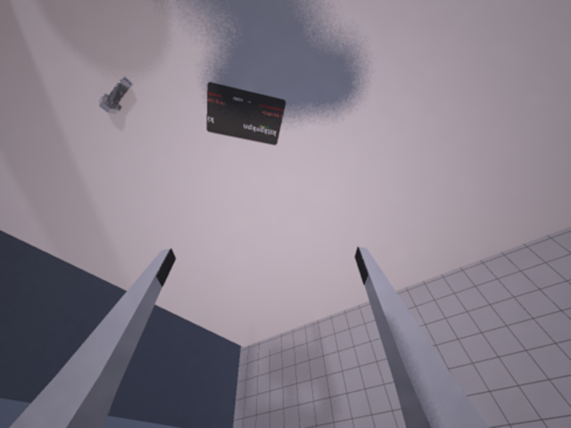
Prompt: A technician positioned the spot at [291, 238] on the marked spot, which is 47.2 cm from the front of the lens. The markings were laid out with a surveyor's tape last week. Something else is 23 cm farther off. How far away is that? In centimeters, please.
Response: 70.2 cm

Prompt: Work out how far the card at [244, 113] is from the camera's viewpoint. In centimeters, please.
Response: ~31.7 cm

